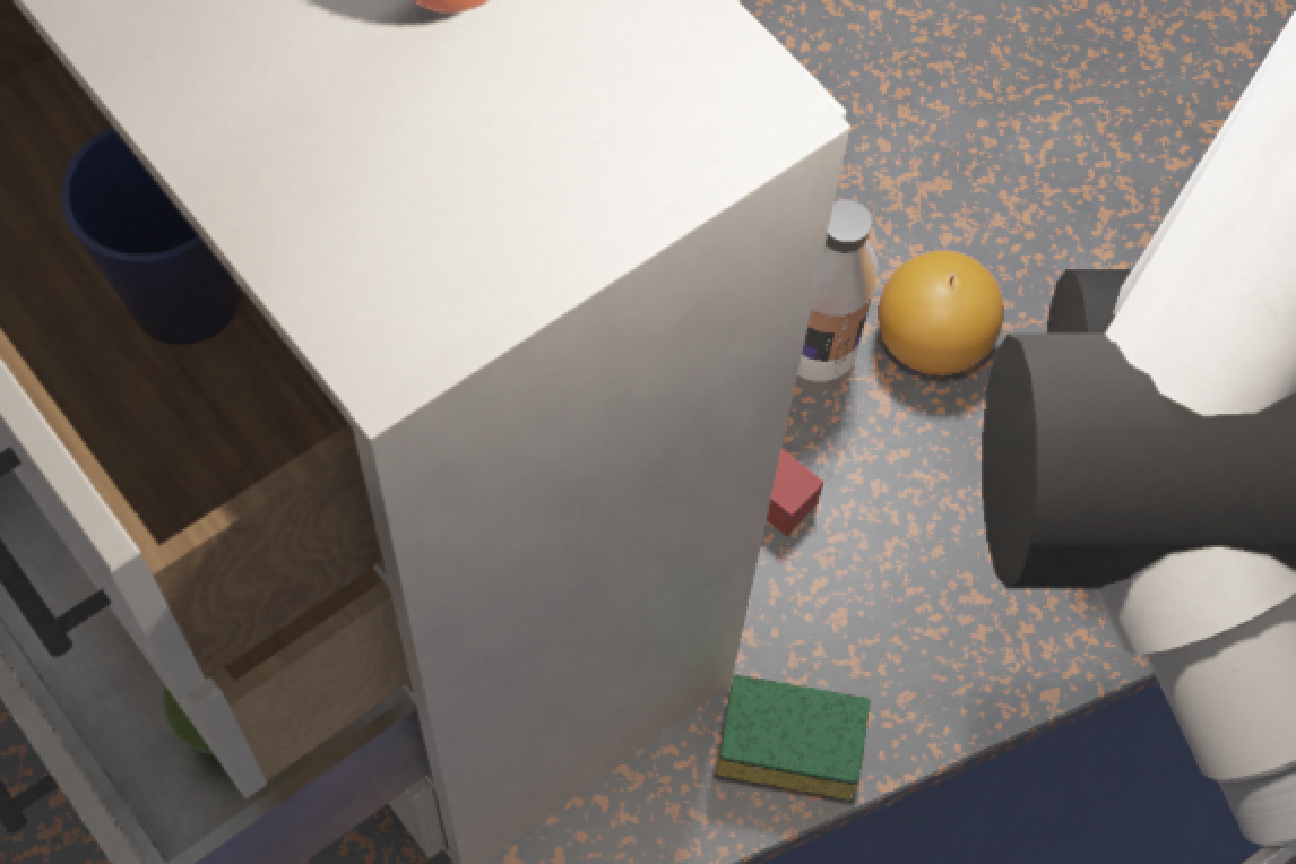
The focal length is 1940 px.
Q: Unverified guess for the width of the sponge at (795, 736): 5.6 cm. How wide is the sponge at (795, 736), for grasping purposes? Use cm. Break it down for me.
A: Depth: about 118.9 cm
Edges: (724, 724), (862, 749)
Apparent size = sqrt((862 - 724)^2 + (749 - 724)^2) = 140 px
True size = depth * apparent size / focal length = 118.9 * 140 / 1940 = 8.6 cm
